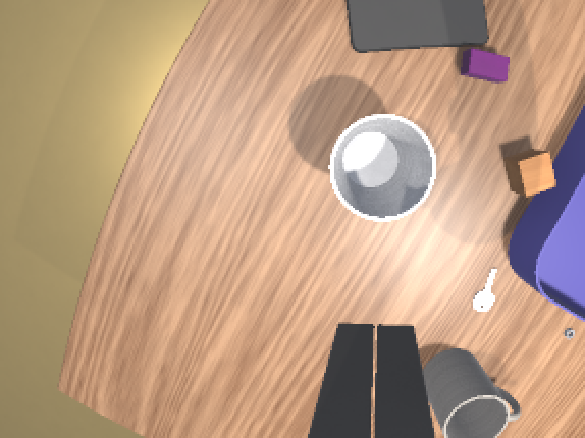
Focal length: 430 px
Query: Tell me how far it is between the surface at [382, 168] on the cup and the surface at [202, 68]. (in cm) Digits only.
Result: 20.6
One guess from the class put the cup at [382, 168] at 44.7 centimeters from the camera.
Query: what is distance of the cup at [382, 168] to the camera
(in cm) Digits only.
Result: 41.8
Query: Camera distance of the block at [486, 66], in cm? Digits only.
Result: 36.9
